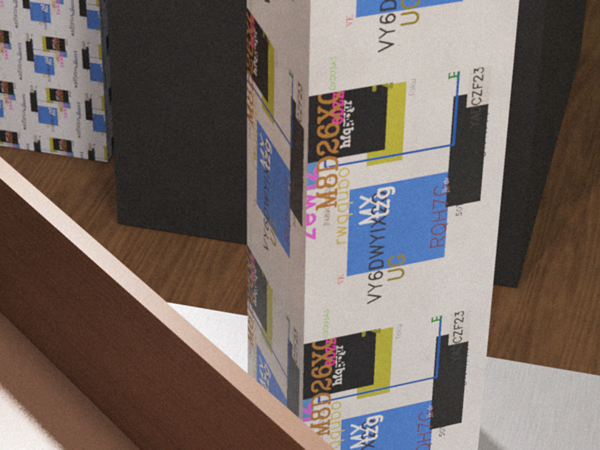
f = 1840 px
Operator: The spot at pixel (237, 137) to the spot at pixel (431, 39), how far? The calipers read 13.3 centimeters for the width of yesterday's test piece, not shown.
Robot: 175.6 centimeters or so.
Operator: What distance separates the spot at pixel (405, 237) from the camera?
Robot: I'd say 62 centimeters.
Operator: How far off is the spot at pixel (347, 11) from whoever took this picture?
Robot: 56.2 centimeters, roughly.
